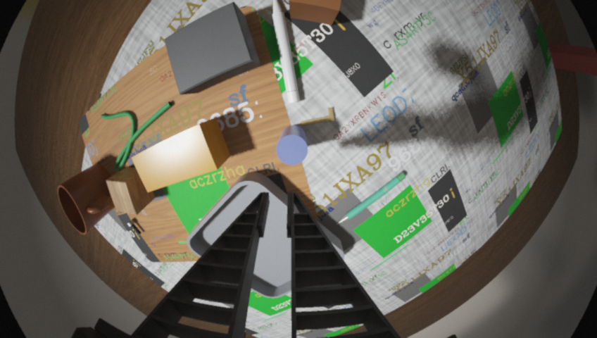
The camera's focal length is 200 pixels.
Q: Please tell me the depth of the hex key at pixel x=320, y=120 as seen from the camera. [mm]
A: Around 197 mm.
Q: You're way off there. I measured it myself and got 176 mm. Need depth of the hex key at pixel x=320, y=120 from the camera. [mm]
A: 176 mm.
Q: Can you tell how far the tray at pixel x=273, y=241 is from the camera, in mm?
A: Around 230 mm.
